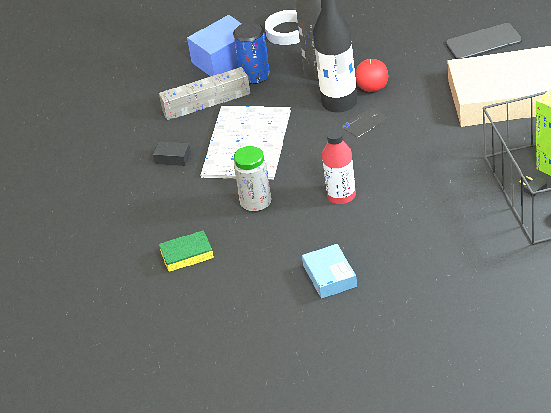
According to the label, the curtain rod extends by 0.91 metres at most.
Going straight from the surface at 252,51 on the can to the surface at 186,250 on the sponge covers 0.55 metres.
